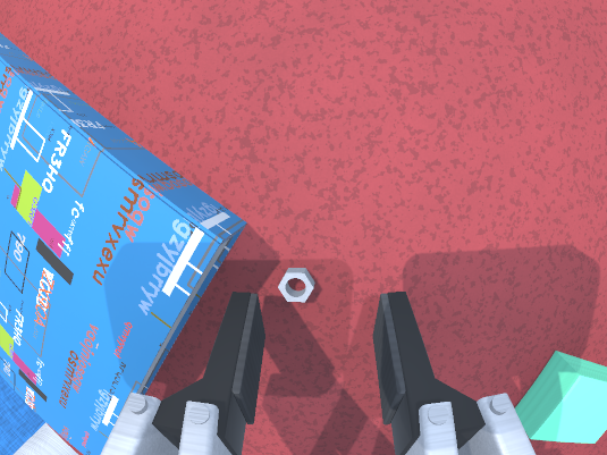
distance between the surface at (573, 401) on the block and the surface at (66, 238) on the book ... 7.3 inches.
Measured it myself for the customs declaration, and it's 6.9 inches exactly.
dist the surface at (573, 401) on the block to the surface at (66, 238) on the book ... 6.9 inches.
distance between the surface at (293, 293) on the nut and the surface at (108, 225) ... 2.2 inches.
